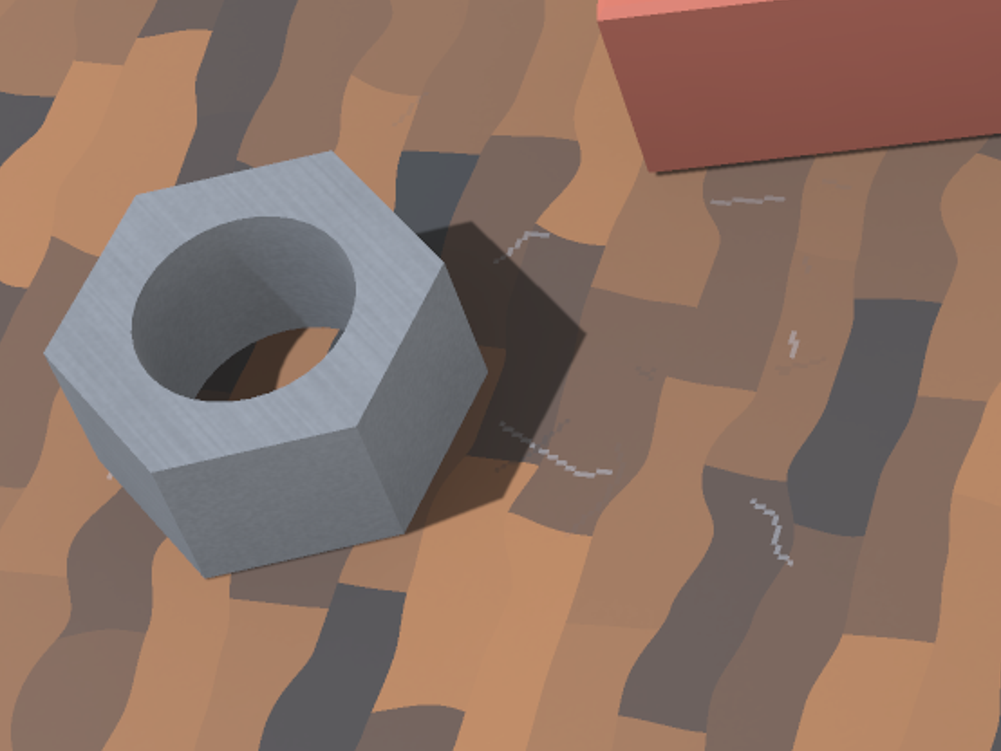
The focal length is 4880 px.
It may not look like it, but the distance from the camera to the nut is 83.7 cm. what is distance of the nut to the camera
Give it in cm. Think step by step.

Distance ≈ 83.7 cm, as given
Answer: 83.7 cm
